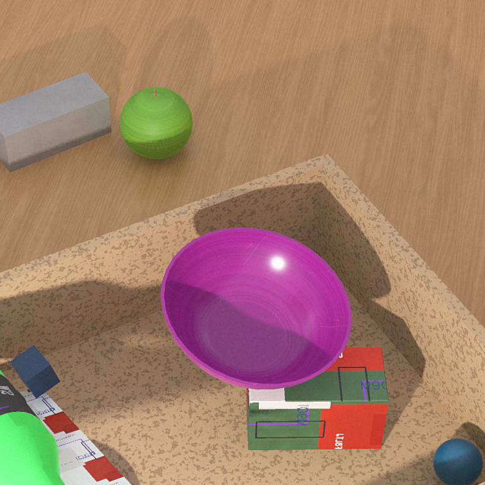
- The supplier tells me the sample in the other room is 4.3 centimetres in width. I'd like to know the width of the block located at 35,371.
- 2.7 centimetres
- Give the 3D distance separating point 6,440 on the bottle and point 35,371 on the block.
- 17.3 centimetres
